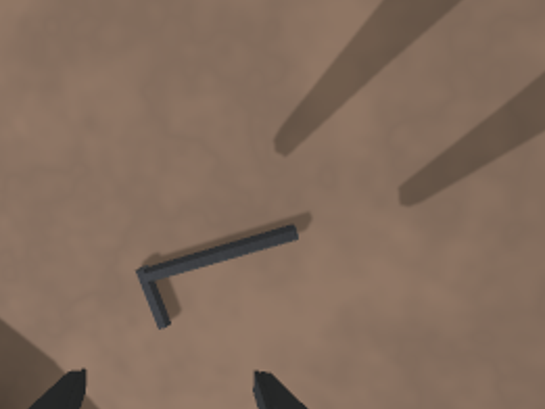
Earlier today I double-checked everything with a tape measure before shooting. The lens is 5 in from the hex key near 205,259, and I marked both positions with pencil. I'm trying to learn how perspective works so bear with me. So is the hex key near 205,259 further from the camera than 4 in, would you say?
yes
